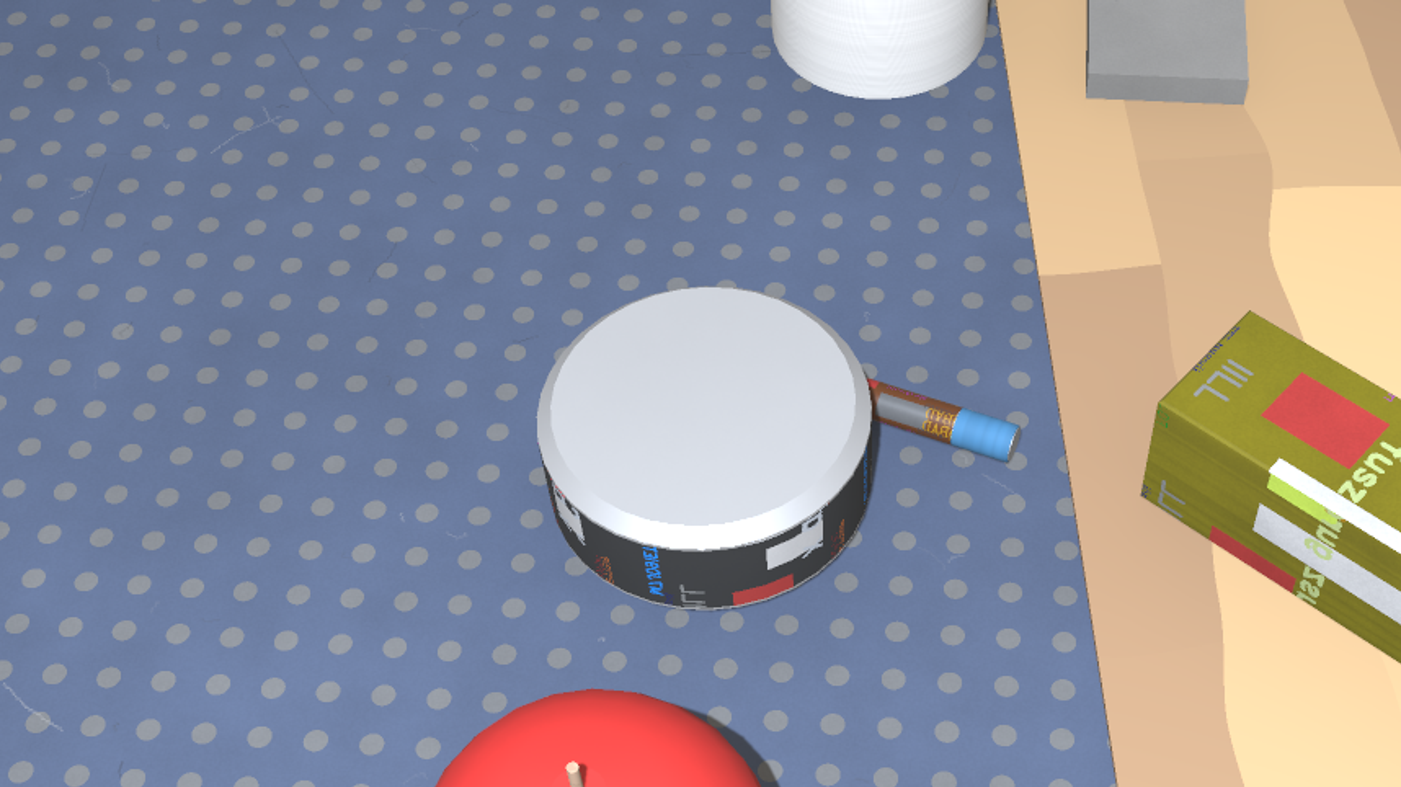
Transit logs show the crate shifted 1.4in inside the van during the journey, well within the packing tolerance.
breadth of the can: 3.3in
